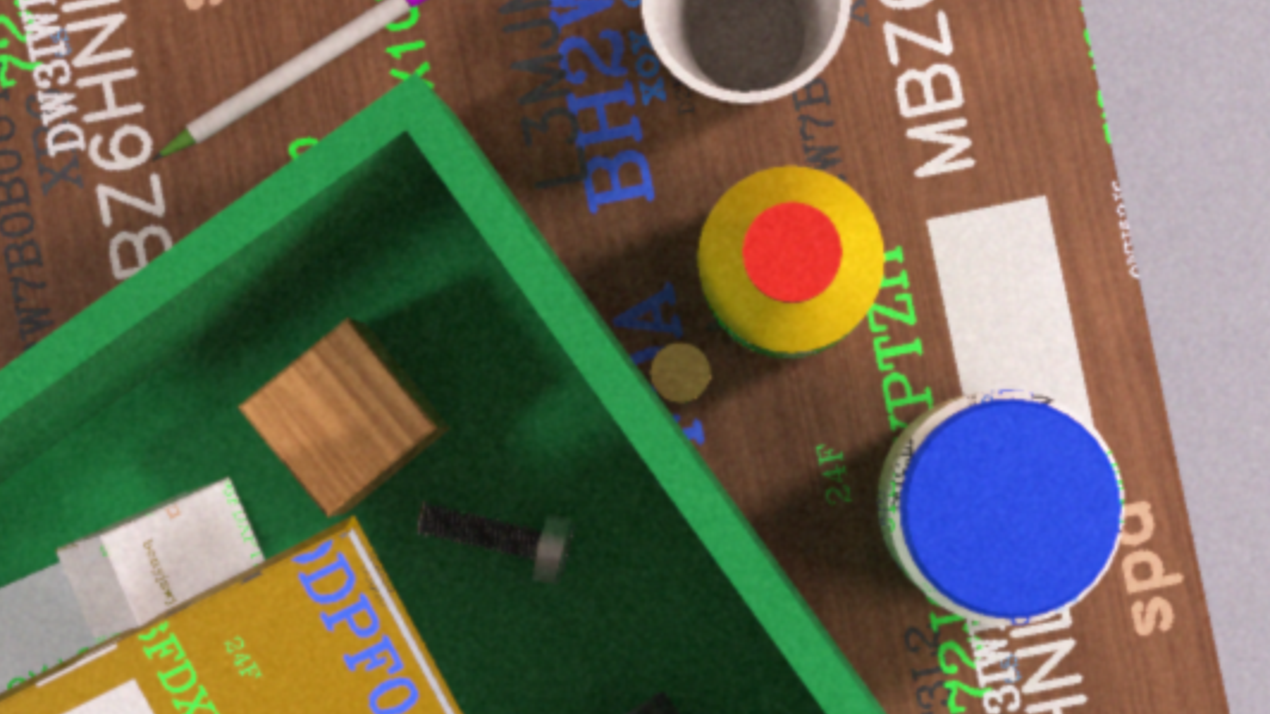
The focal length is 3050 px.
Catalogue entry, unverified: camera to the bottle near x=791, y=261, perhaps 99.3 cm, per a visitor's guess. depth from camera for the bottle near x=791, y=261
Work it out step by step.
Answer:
Real size ~ 5.7 cm
Endpoints: (698, 262), (882, 262)
Size in pixels = 882 - 698 = 184 px
Distance from the camera = focal length * real size / size in pixels = 3050 * 5.7 / 184 = 94.5 cm
